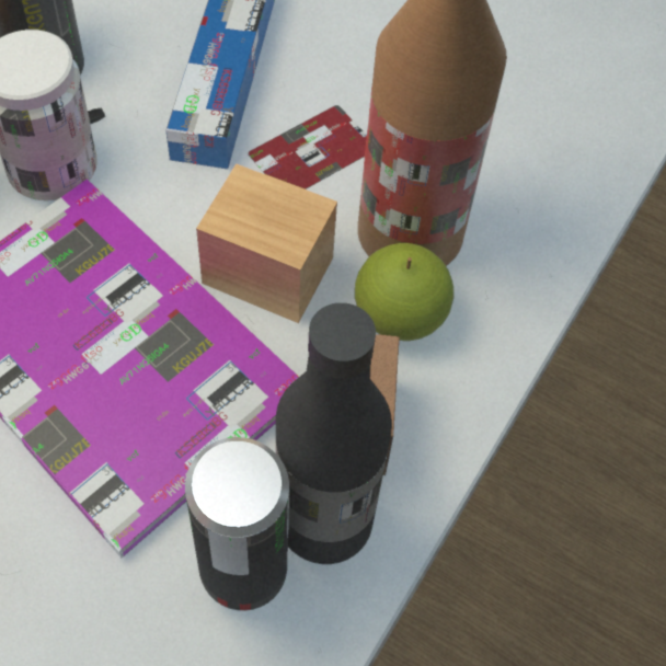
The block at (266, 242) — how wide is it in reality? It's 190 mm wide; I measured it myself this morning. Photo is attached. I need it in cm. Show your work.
Real span = 19.0 cm, as given
So the width is 19.0 cm.
